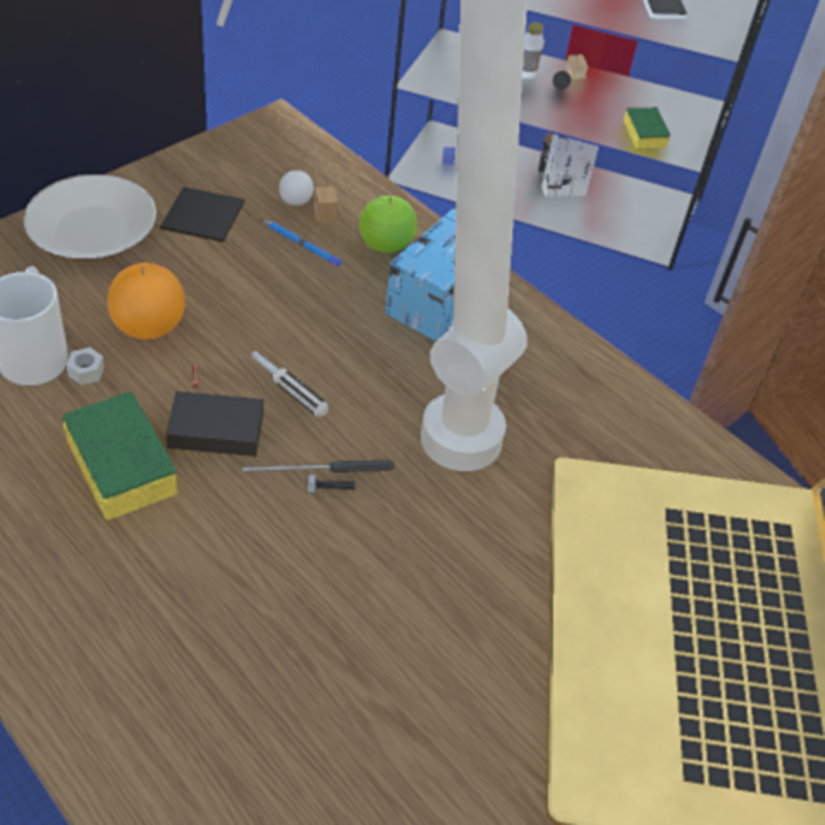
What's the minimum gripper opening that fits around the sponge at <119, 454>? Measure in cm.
7.4 cm.
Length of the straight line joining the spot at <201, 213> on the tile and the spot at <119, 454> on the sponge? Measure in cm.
39.2 cm.
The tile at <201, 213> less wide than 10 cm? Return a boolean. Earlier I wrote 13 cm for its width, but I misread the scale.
True
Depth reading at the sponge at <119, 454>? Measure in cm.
106.6 cm.
